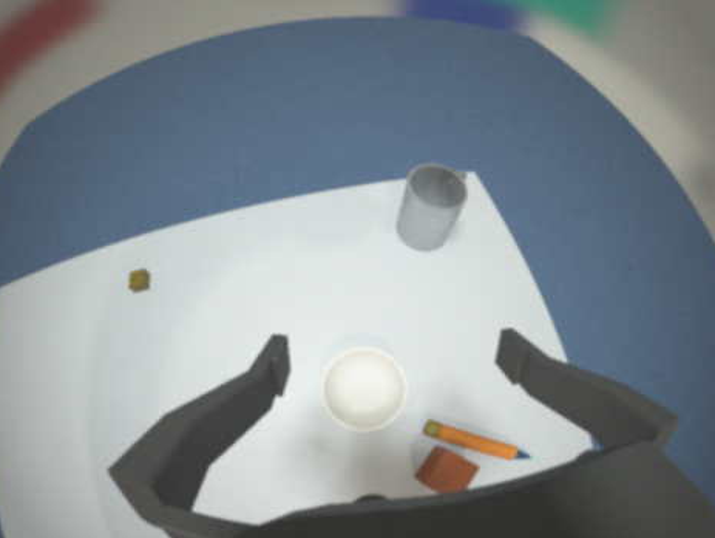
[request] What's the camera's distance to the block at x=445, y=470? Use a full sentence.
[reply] The depth of the block at x=445, y=470 is 20.9 cm.
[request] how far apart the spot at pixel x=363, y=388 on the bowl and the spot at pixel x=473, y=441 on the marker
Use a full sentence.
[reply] A string stretched from the spot at pixel x=363, y=388 on the bowl to the spot at pixel x=473, y=441 on the marker would measure 11.9 cm.
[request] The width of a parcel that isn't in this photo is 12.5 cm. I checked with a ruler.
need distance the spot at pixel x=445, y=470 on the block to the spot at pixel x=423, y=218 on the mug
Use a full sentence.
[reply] The segment joining the spot at pixel x=445, y=470 on the block and the spot at pixel x=423, y=218 on the mug has a length of 23.9 cm.
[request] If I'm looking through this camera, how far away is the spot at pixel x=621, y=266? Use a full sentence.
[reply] The camera is separated from the spot at pixel x=621, y=266 by 149 cm.
